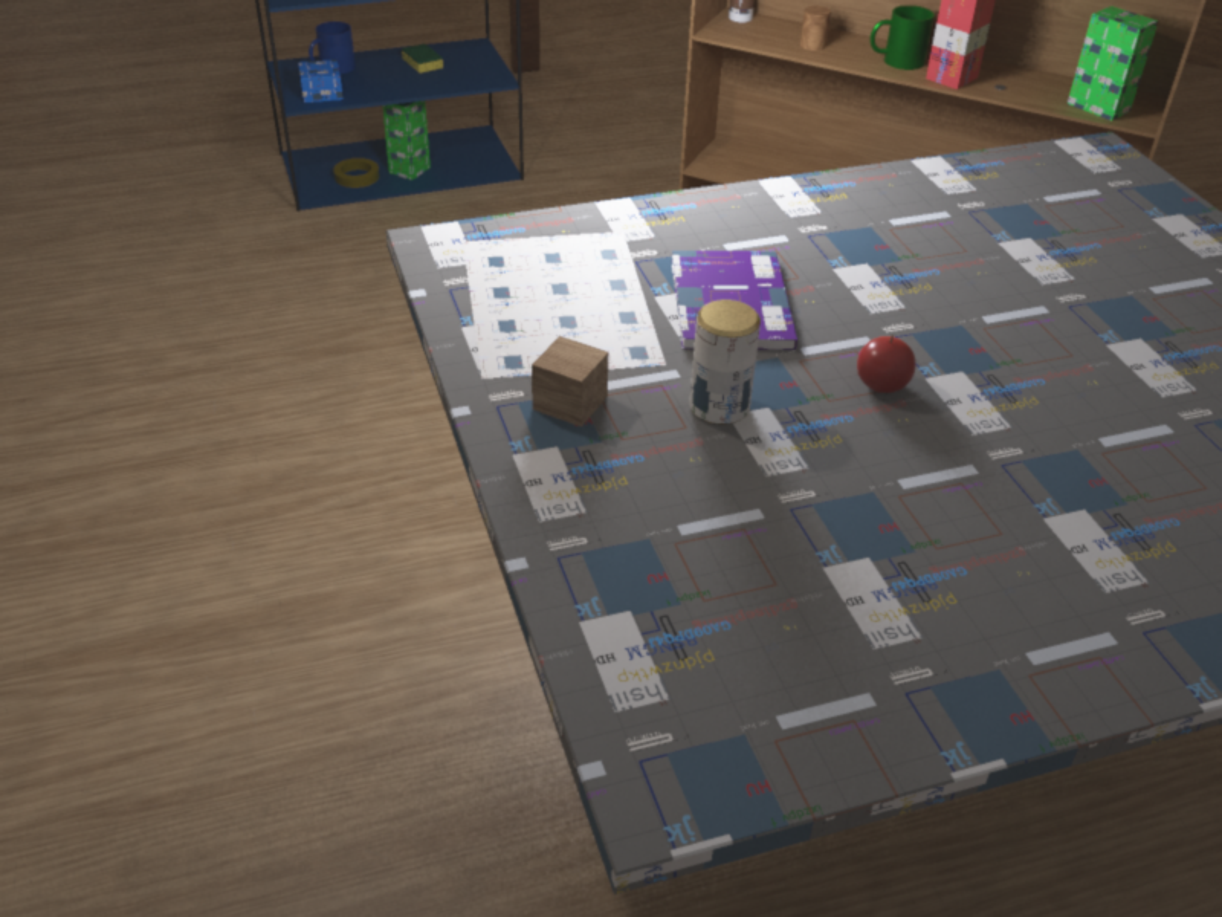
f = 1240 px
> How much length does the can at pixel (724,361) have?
about 0.13 m
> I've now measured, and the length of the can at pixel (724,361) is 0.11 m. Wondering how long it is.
0.11 m
